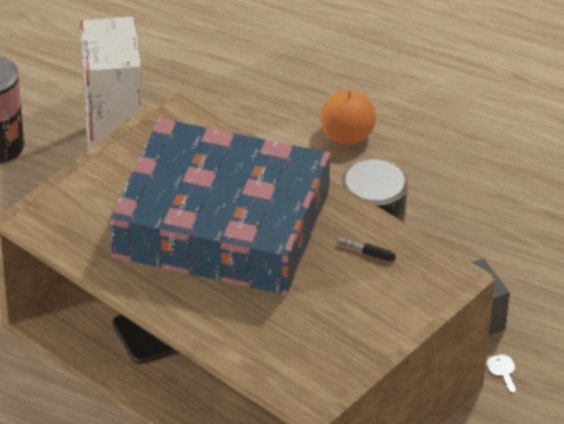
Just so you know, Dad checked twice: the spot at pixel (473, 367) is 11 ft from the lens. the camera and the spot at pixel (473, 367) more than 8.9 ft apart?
yes
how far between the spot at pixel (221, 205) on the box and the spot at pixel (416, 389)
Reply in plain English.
Straight line: 1.2 ft.
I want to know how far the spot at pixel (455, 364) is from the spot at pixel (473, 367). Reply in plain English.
0.2 ft
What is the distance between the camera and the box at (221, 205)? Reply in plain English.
The depth is 10.7 ft.
